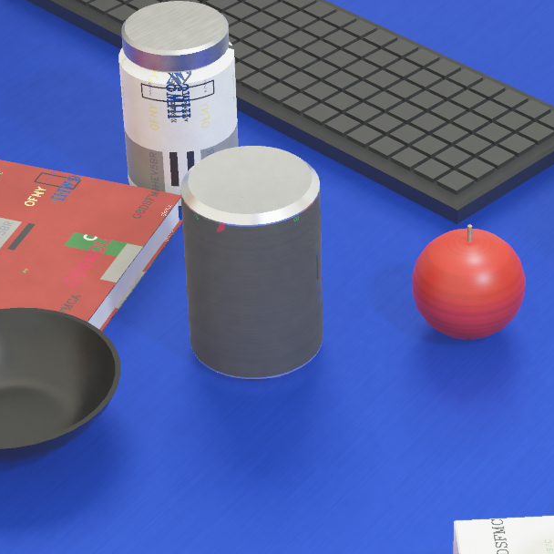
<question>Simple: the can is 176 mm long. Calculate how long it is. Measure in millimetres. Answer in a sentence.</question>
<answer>It's 176 mm long.</answer>
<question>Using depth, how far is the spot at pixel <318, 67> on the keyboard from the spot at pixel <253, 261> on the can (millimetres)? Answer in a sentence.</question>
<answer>I get 440 mm.</answer>
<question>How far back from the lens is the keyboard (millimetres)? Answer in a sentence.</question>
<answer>That's 2021 mm.</answer>
